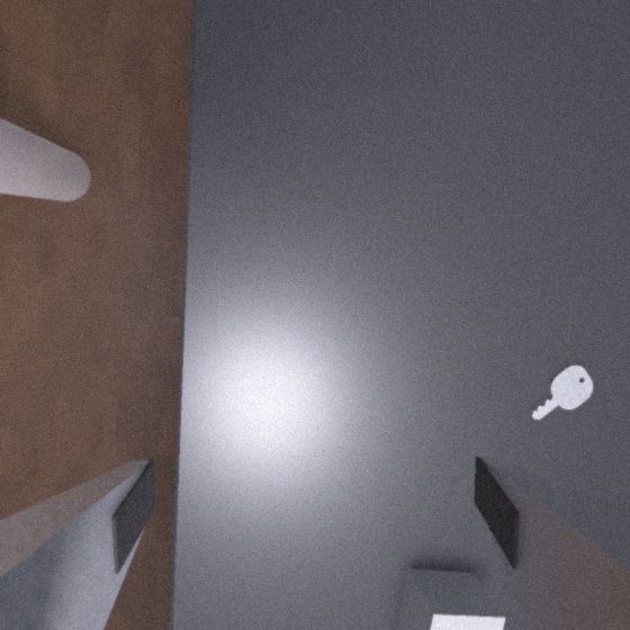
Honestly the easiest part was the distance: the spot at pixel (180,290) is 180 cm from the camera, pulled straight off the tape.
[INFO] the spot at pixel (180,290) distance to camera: 180 cm
